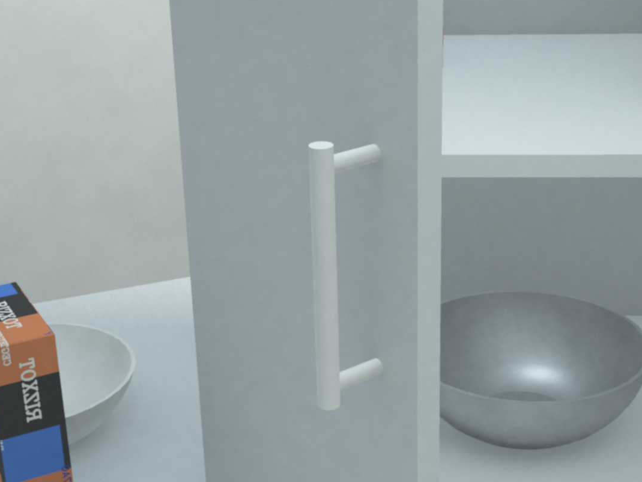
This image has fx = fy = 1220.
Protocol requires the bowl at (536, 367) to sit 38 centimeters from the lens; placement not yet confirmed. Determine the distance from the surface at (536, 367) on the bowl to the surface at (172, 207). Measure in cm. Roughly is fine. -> 60
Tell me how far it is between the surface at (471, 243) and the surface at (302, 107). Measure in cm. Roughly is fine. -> 48
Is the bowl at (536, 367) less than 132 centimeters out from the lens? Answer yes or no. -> Yes
